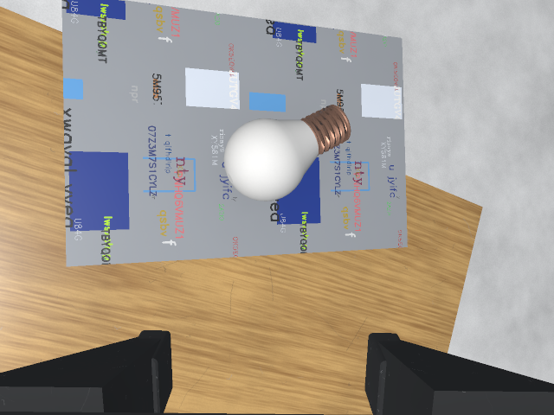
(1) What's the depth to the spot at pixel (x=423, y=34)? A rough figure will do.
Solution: 14 inches
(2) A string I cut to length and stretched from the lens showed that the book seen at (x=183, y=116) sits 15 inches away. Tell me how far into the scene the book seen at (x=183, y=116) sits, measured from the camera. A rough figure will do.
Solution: 15 inches
